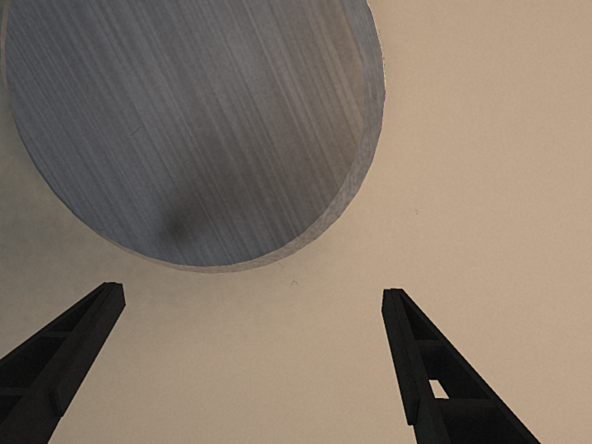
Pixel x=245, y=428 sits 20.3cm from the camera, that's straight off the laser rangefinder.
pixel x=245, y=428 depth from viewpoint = 20.3cm
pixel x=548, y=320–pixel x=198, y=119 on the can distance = 12.7cm
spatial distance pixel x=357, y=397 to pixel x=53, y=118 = 13.9cm
